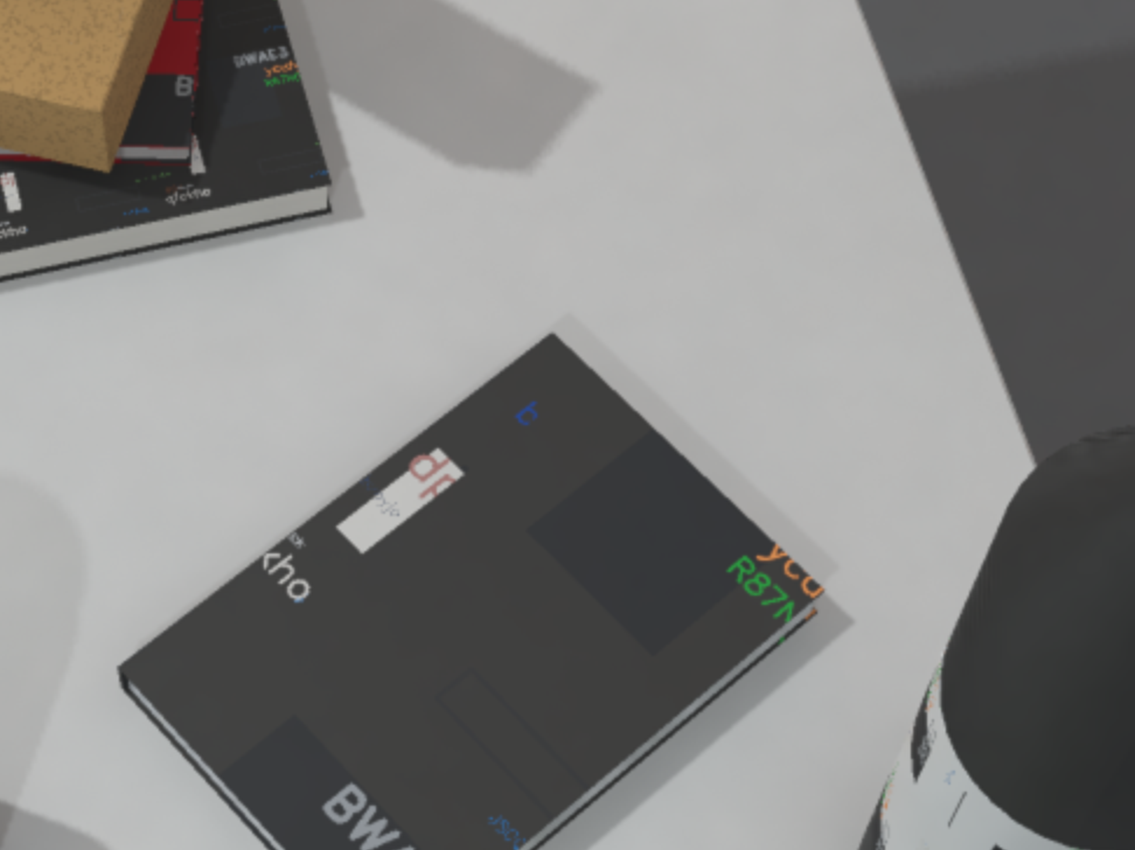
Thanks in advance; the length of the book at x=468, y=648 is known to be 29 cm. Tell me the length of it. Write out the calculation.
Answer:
Real size = 29.0 cm (from the question)
Answer: 29.0 cm
